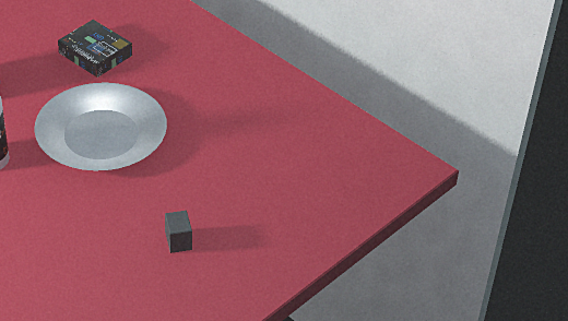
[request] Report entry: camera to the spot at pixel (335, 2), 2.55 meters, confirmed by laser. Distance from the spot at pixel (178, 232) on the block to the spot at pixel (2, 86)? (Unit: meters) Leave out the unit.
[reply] 0.55
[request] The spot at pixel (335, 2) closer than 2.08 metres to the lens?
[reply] no
